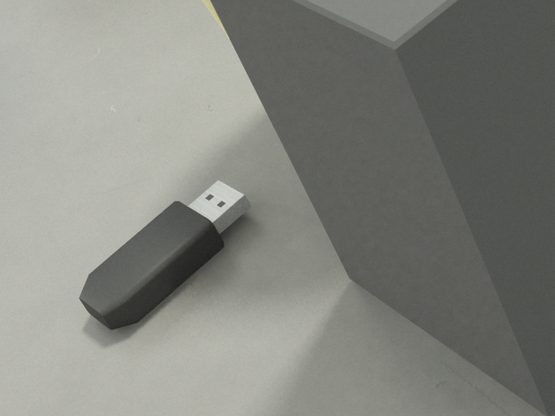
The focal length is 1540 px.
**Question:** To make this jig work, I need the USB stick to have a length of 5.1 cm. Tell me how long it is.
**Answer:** The true length of the USB stick, not its pixel size, is 4.9 cm.

